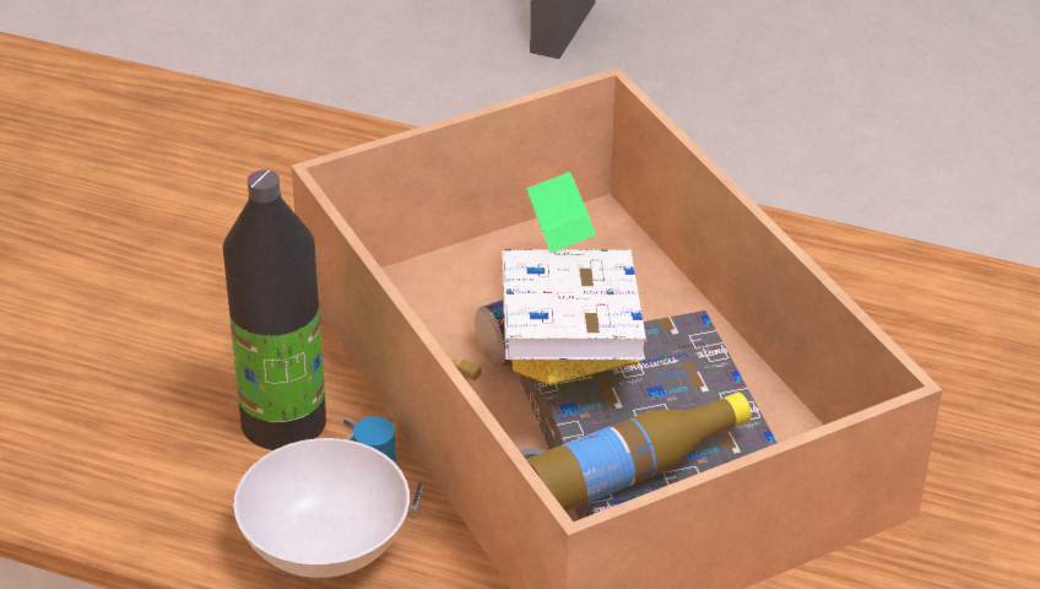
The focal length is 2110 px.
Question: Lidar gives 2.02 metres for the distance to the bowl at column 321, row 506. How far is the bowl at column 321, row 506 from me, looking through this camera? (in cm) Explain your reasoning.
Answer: Depth = 202.0 cm (your figure)
No estimate is needed, so the answer is 202.0 cm.
